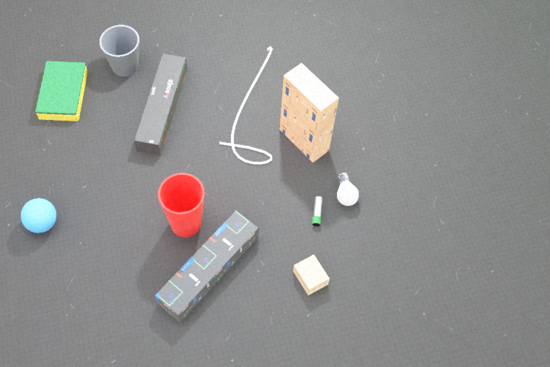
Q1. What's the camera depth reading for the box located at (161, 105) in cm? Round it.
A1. It's roughly 136 cm from the lens.

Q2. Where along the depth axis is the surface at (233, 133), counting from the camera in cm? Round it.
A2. It's 137 cm away.

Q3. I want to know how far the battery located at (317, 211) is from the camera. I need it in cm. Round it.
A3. The camera is 130 cm from the battery located at (317, 211).

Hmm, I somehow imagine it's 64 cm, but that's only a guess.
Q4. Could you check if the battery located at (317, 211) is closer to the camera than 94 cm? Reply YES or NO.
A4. NO

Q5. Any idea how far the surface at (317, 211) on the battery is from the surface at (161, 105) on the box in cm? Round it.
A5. It's about 33 cm.

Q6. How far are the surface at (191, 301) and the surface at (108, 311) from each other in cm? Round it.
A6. About 14 cm apart.

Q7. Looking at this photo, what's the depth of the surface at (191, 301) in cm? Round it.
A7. Somewhere near 119 cm.

